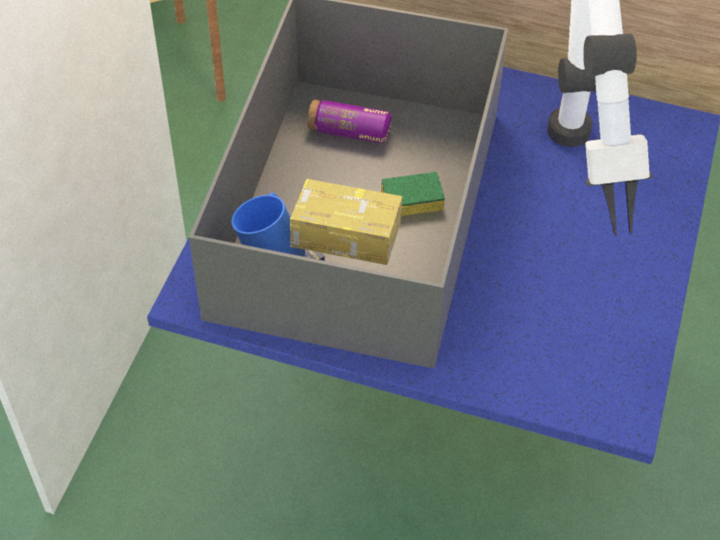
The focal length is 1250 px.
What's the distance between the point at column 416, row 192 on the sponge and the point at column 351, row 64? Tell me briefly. My estimate is 0.32m.
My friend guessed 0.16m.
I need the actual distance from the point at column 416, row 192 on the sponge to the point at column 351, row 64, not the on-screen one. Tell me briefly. My estimate is 0.32m.
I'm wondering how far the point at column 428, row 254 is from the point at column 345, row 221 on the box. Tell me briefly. Roughly 0.27m.
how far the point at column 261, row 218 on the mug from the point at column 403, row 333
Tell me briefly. approx 0.31m
